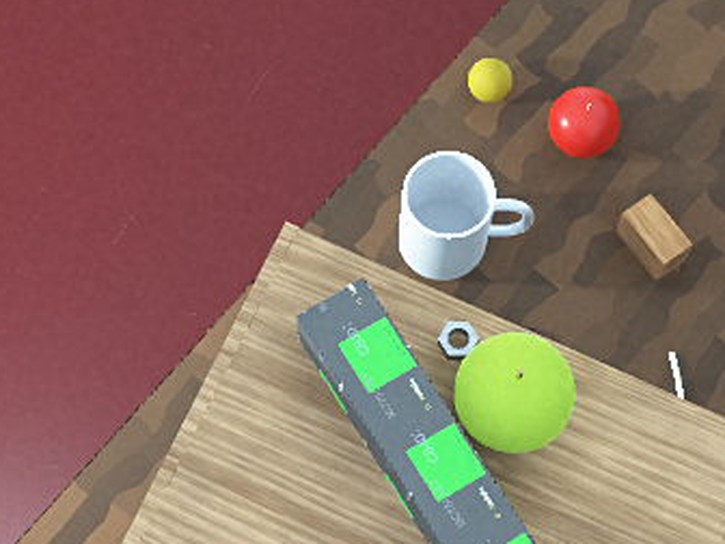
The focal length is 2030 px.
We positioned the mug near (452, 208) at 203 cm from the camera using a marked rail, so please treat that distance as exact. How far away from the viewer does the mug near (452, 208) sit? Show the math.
Depth = 203.0 cm (given)
There's nothing to calculate: the depth is 203.0 cm.
